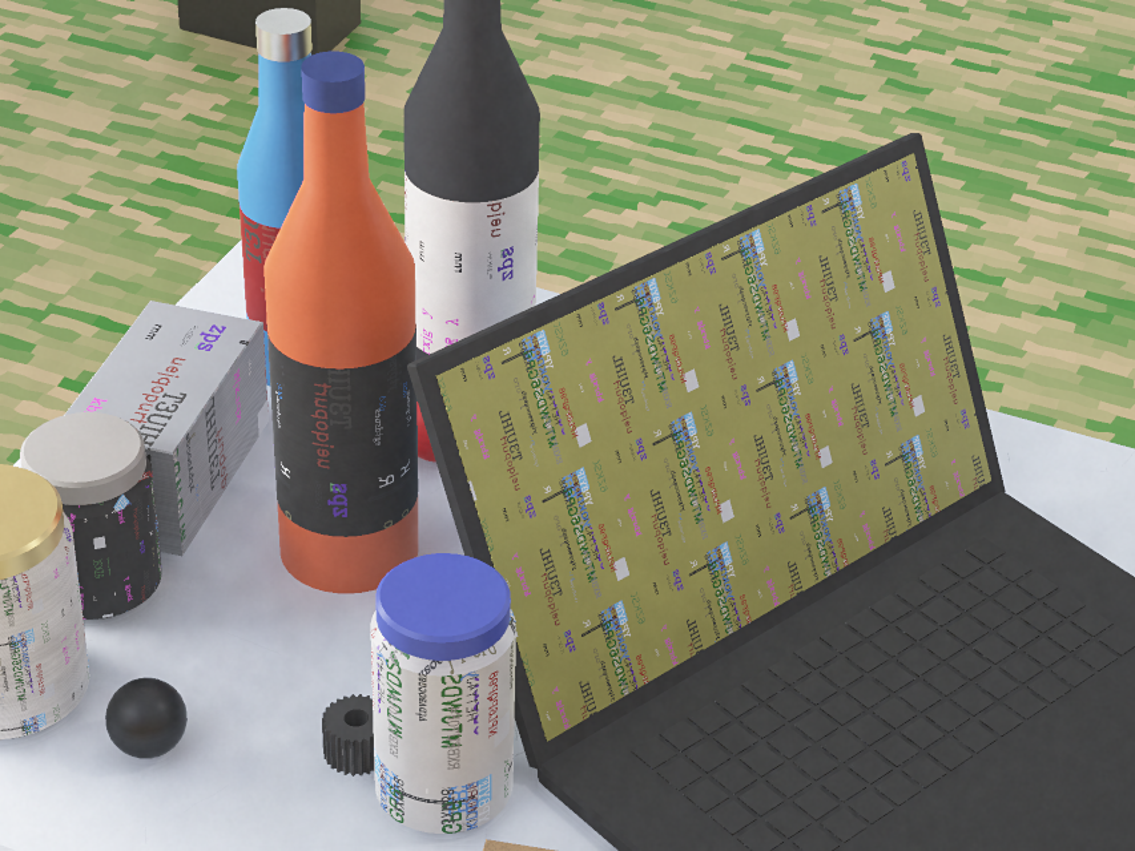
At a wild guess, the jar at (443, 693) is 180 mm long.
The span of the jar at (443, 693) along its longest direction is 138 mm.
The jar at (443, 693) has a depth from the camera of 1144 mm.
